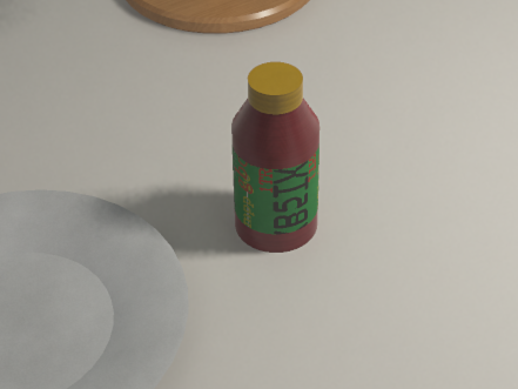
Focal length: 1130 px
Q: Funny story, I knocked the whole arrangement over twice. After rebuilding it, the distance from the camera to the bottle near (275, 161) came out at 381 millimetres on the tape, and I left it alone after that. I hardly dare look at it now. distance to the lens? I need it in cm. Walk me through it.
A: Depth = 38.1 cm (your figure)
No estimate is needed, so the answer is 38.1 cm.
